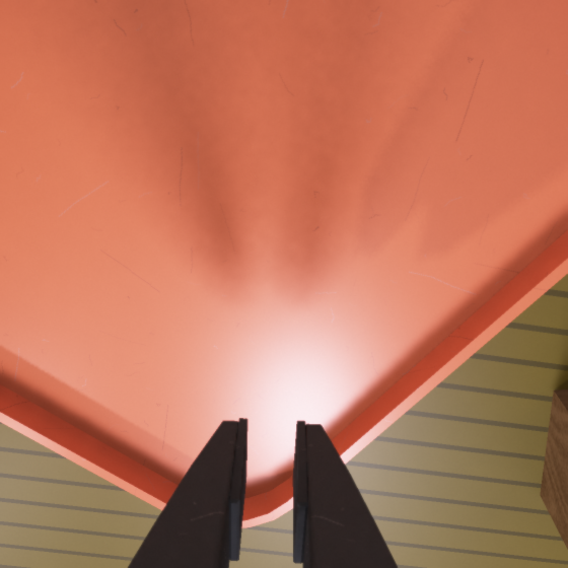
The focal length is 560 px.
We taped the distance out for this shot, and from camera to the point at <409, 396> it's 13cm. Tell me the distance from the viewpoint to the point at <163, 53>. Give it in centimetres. The camera is 10.4cm from the point at <163, 53>.
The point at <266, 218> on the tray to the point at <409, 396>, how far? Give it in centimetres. Straight line: 5.3cm.
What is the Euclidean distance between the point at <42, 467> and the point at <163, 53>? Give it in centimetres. I get 11.6cm.
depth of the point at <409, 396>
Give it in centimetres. That's given as 13cm.
